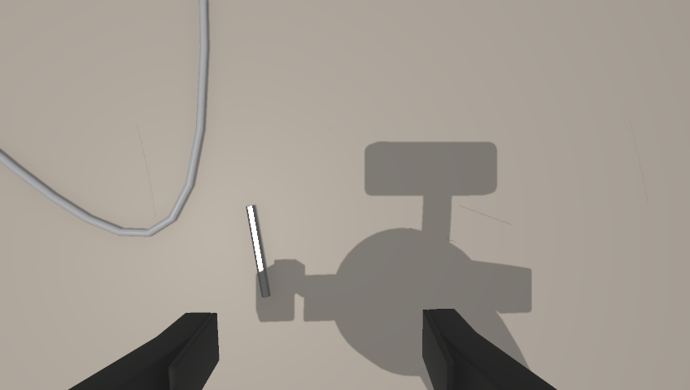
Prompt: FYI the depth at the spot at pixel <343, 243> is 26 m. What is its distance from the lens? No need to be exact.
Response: I think there's been a mix-up: it looks like 26 centimeters, not 26 m.

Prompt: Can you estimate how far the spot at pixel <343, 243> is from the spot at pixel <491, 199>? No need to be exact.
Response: 9 centimeters

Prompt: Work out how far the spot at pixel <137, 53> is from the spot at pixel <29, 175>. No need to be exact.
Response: 9 centimeters

